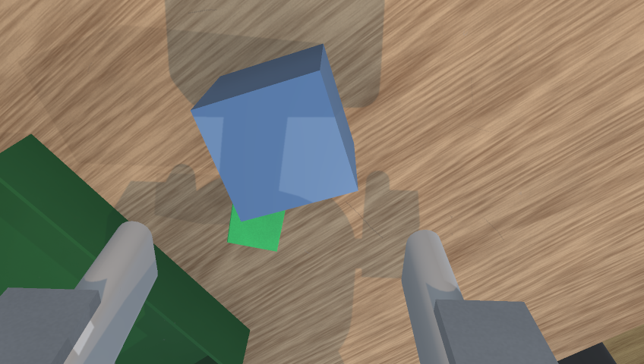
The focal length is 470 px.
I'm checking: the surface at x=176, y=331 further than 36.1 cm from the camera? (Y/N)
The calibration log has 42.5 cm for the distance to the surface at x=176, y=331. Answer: Y
